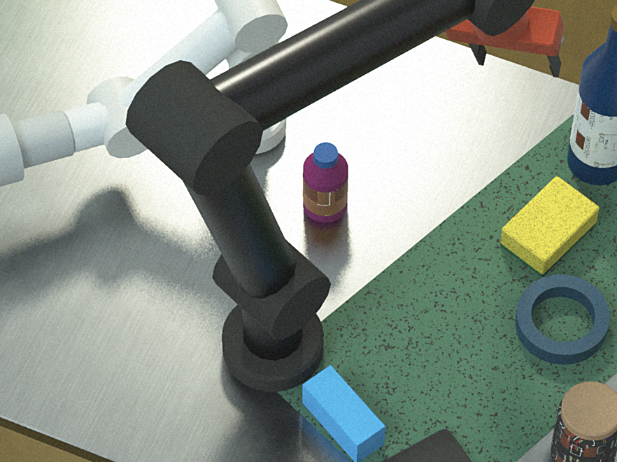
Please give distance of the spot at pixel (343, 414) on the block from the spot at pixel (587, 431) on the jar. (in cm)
28
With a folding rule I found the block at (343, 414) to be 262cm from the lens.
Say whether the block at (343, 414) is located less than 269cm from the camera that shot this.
yes
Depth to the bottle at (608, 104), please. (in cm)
269
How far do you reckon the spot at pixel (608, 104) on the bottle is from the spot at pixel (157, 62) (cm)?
50
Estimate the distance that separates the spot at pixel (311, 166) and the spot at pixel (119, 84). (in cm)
24
